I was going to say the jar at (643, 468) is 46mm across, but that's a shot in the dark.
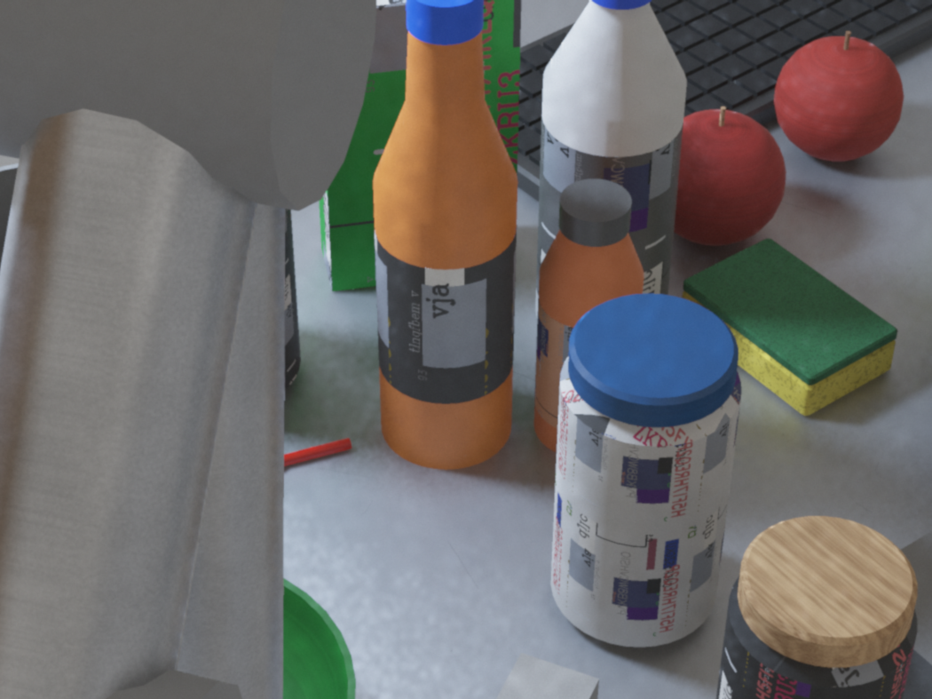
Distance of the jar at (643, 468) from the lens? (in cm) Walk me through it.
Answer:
Actual size: about 6.7 cm
Edges: (556, 465), (731, 474)
Size in the image = sqrt((731 - 556)^2 + (474 - 465)^2) = 175 px
Focal length: about 2060 px
Depth = focal length * actual size / size in the image = 2060 * 6.7 / 175 = 78.9 cm
